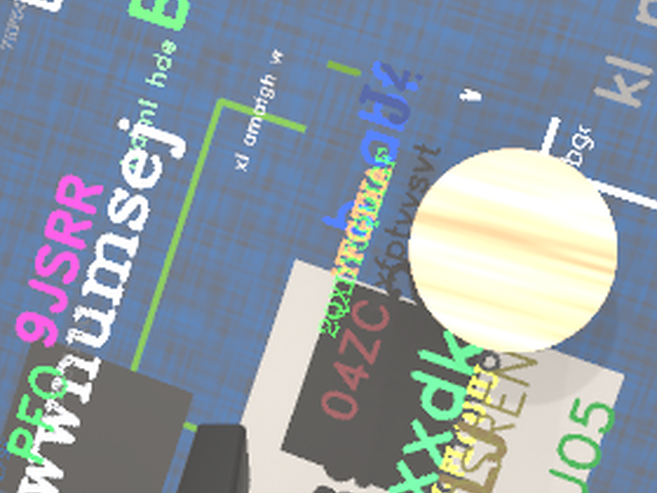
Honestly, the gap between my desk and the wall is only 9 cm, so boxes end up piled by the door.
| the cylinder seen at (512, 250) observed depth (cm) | 15 |
